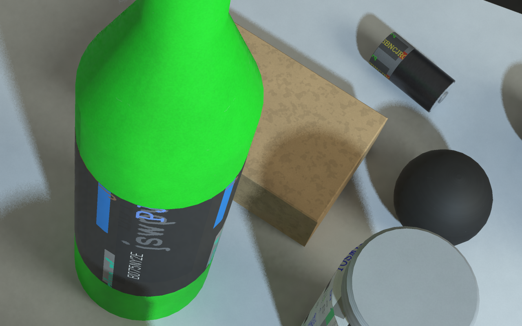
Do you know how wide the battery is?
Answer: 2.5 centimetres
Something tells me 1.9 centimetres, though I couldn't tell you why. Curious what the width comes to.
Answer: 2.5 centimetres
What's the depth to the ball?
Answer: 56 centimetres
